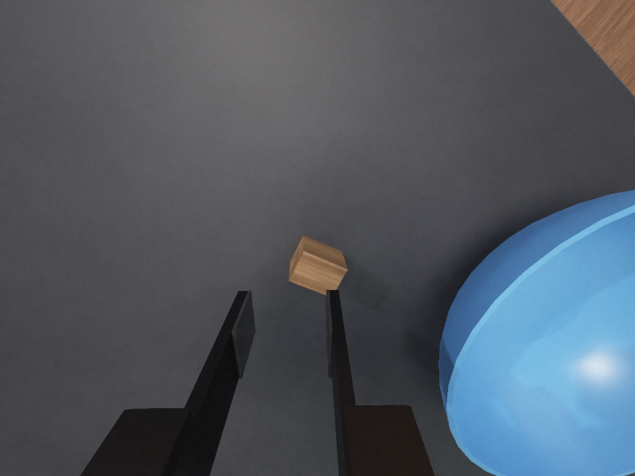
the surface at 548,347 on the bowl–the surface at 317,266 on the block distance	194 millimetres
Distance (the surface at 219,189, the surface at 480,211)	156 millimetres
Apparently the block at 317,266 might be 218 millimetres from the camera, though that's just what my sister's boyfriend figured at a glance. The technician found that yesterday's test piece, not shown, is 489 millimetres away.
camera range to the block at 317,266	148 millimetres
